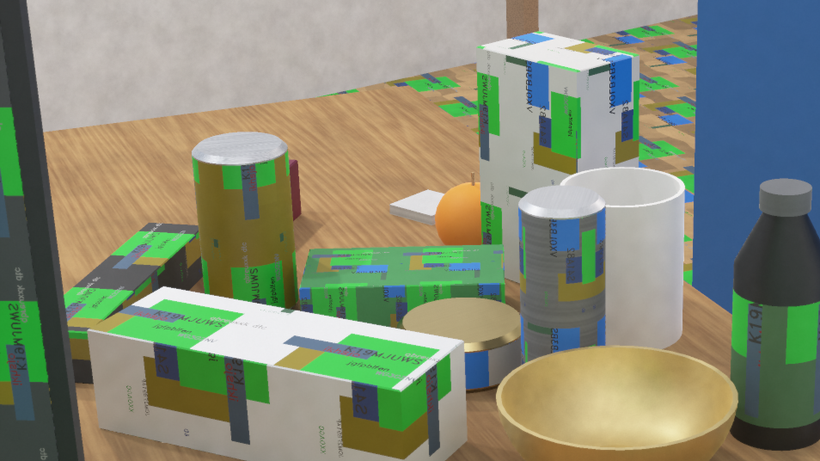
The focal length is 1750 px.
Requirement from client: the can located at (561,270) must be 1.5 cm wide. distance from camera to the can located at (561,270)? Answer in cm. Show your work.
True size ≈ 5.2 cm
Edges: (520, 274), (605, 274)
Size in the image = 605 - 520 = 85 px
Depth = focal length × true size / size in the image = 1750 × 5.2 / 85 = 107.1 cm
